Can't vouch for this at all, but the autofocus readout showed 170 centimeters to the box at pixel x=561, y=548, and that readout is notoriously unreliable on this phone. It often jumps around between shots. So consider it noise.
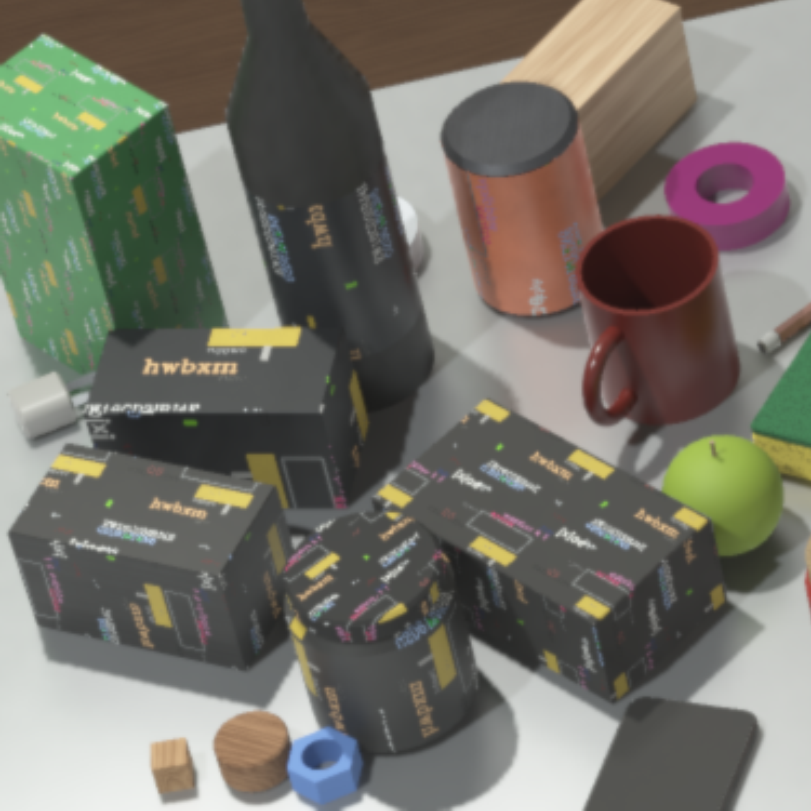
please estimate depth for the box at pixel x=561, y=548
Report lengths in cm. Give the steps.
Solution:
Real span: about 10.4 cm
Edges: (499, 636), (601, 458)
Span in the image = sqrt((601 - 499)^2 + (636 - 458)^2) = 205 px
Focal length: about 5820 px
Depth = focal length * real span / span in the image = 5820 * 10.4 / 205 = 295.3 cm
